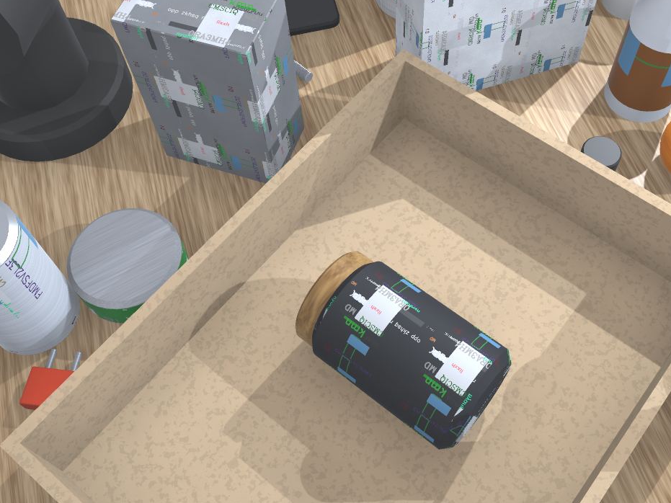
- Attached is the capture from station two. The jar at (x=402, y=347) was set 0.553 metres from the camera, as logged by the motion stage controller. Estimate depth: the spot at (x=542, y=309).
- 0.653 metres
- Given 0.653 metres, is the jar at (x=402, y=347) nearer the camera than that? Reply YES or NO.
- YES
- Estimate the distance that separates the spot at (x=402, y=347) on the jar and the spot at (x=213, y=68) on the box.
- 0.254 metres
